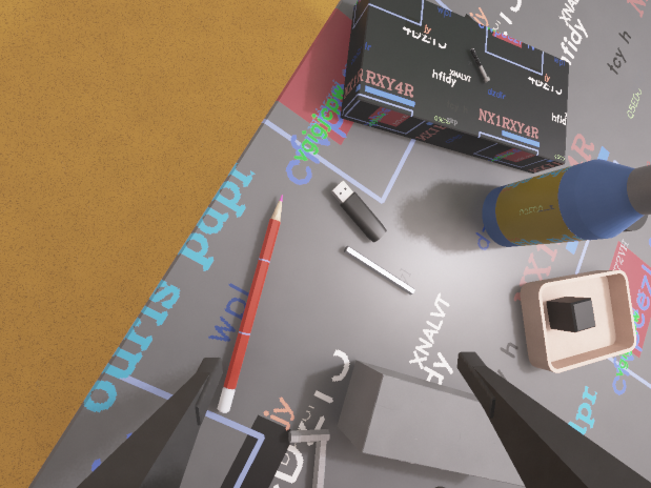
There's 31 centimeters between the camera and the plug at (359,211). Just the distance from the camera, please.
31 centimeters
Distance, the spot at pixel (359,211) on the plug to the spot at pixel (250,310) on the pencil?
12.3 centimeters
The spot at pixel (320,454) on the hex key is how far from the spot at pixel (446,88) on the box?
32.8 centimeters
